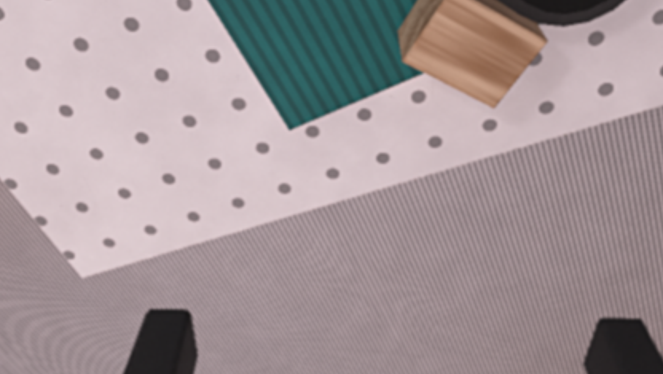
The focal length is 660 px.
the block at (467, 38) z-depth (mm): 339
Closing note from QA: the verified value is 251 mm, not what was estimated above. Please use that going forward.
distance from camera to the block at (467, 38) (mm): 251
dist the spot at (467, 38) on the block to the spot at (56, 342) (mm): 1169
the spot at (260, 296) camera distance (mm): 1130
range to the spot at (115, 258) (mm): 369
